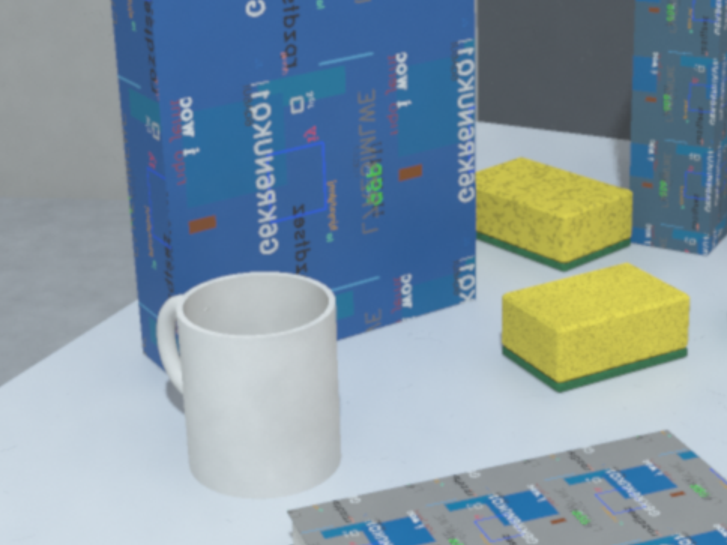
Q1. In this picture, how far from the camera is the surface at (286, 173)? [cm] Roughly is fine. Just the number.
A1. 87

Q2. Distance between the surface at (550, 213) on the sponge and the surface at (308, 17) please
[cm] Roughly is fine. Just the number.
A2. 25

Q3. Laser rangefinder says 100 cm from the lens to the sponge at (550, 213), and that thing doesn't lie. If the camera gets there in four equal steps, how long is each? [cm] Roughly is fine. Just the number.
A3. 25

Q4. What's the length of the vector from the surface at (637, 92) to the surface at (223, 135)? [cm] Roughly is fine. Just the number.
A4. 31

